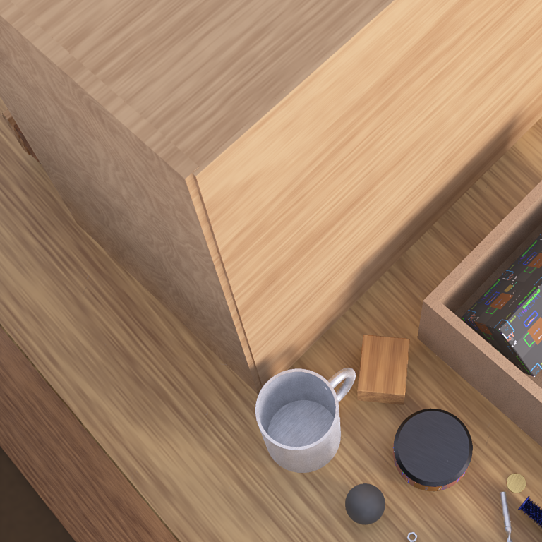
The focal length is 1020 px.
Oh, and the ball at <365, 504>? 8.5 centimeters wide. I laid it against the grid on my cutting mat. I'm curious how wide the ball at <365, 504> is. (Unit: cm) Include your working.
Real span = 8.5 cm (given)
Answer: 8.5 cm
